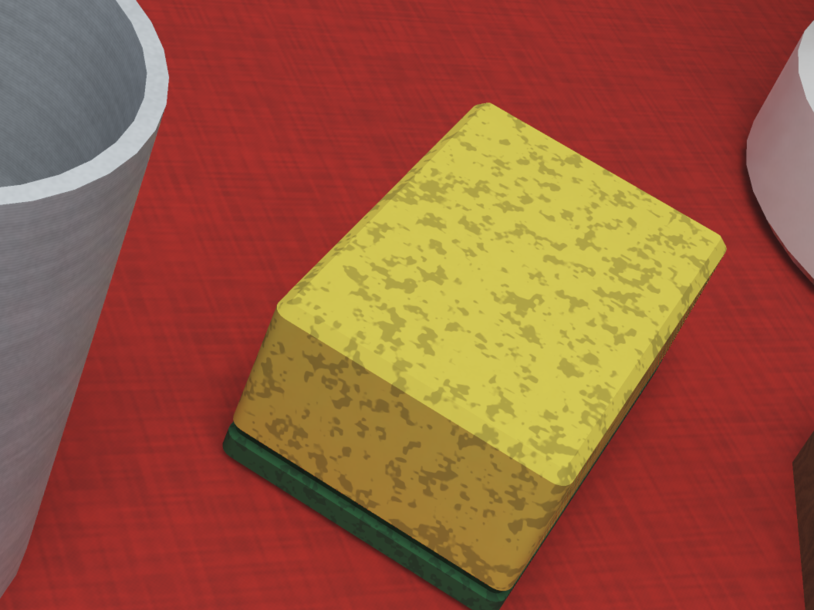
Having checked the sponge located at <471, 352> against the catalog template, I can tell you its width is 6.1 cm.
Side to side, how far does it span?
6.1 cm
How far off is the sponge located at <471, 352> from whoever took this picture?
34.6 cm
